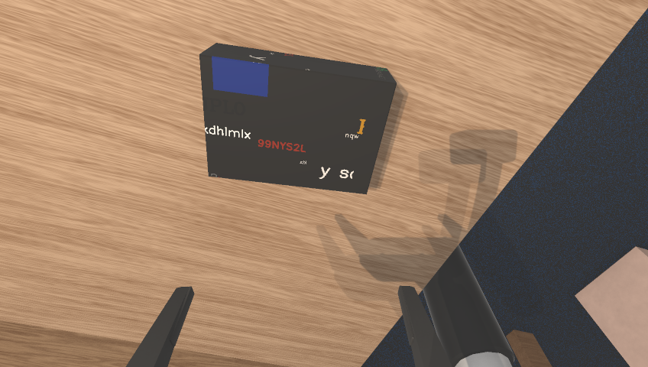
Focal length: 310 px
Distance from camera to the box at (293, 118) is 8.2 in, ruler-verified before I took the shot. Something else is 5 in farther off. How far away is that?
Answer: 13.2 in
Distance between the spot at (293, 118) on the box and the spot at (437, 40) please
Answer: 4.5 in
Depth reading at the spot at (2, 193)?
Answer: 11.3 in
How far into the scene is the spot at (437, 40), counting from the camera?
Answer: 8.6 in
